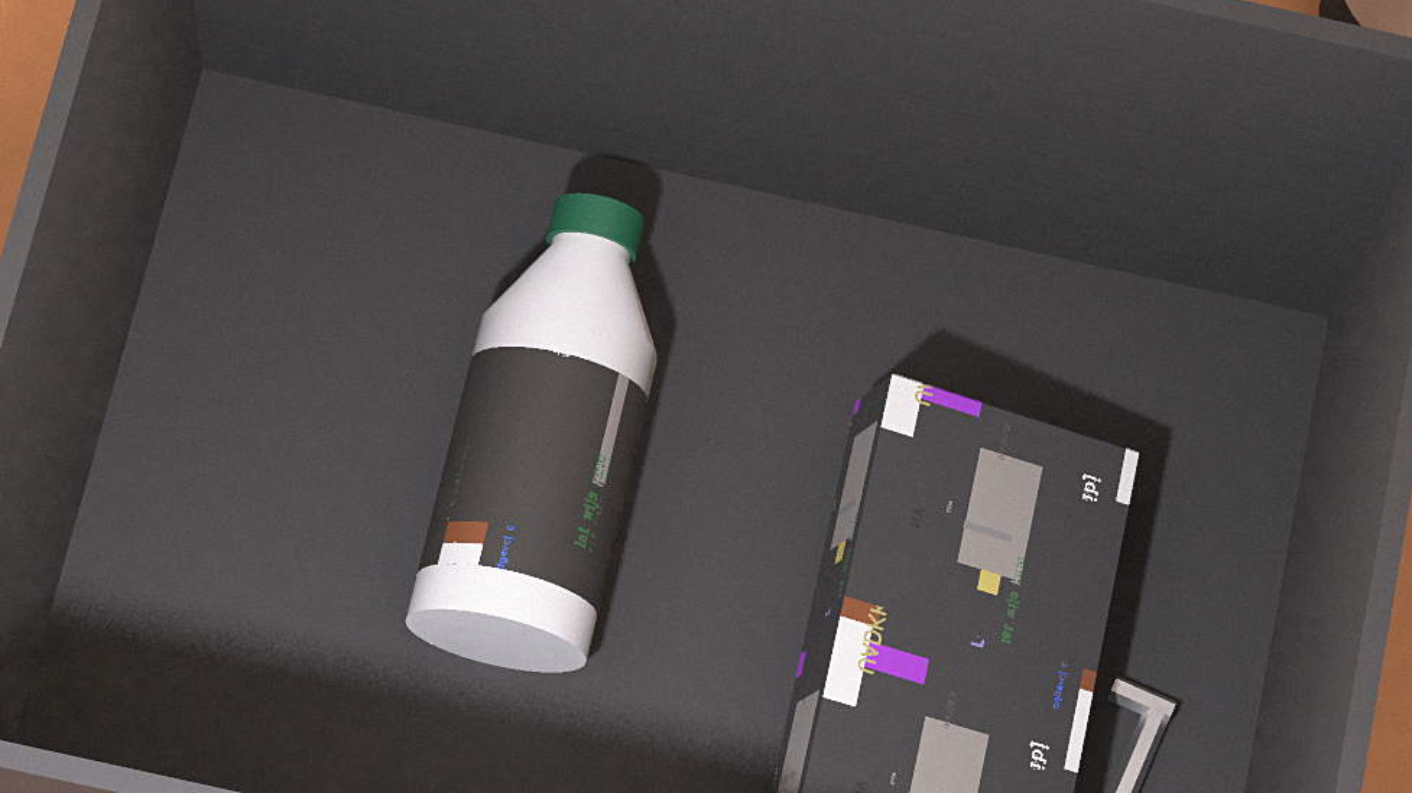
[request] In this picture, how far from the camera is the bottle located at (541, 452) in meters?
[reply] The depth is 1.46 m.
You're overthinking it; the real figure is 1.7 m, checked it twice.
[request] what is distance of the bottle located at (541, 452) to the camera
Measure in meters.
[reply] That's 1.7 m.
